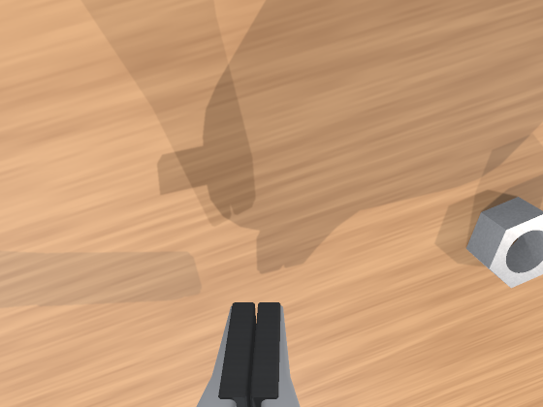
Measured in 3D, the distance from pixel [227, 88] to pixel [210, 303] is 70 millimetres.
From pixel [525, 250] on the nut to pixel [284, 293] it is 89 millimetres.
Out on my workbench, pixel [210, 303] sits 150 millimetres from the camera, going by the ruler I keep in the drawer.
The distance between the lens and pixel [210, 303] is 150 millimetres.
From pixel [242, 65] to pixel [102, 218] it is 59 millimetres.
